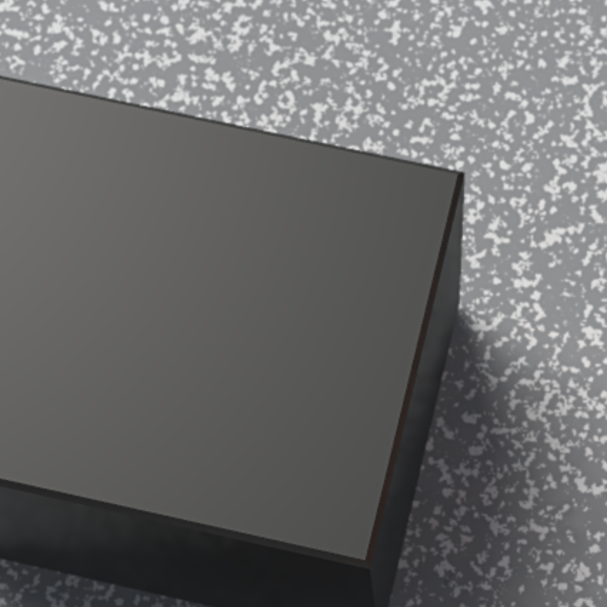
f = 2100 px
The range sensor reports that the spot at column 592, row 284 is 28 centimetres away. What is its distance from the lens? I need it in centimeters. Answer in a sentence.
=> That's given as 28 centimetres.
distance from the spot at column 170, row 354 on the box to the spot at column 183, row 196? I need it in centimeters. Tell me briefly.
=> Straight line: 1.9 centimetres.
